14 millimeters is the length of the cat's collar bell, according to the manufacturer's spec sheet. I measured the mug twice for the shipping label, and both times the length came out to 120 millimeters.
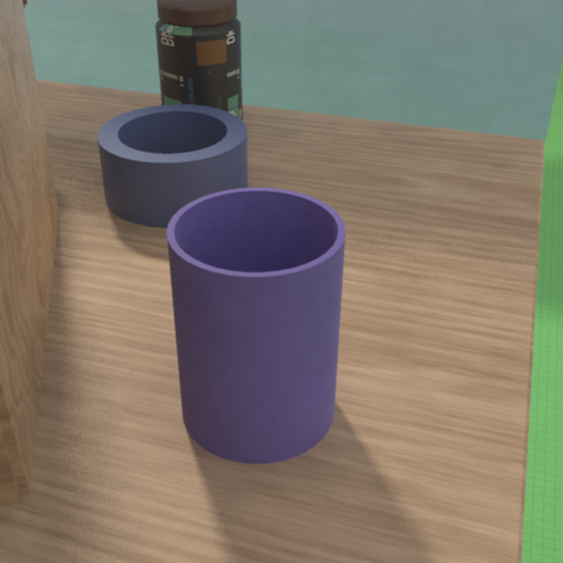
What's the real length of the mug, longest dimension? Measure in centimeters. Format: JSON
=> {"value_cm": 12}
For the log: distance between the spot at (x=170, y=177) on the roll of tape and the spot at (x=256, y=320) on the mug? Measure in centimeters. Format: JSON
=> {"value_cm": 21.9}
